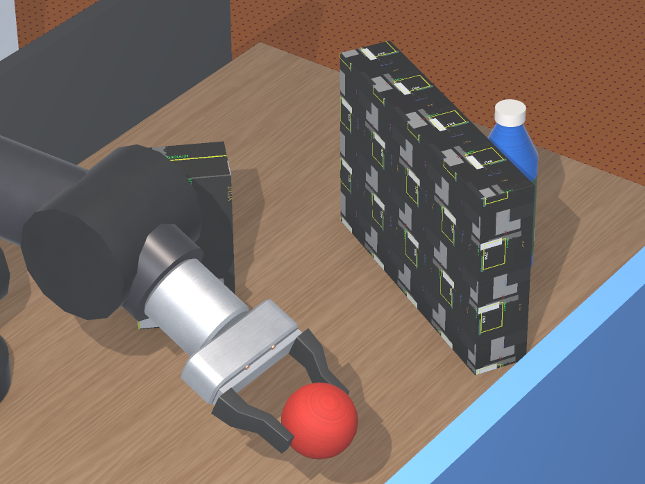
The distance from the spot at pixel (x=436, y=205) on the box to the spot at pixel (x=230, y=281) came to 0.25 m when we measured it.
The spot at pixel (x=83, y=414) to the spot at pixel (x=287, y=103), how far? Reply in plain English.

I get 0.66 m.

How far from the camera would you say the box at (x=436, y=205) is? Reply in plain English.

2.67 m from the camera.

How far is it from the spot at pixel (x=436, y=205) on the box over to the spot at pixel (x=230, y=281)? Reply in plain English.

0.25 m

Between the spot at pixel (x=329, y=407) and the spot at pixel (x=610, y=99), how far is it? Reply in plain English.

2.52 m

